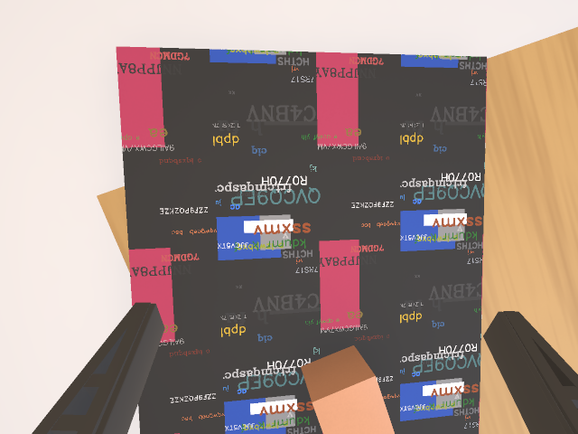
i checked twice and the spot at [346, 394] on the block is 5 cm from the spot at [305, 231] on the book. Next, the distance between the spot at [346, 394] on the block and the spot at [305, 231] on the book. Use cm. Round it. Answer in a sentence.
The spot at [346, 394] on the block and the spot at [305, 231] on the book are 5 cm apart.

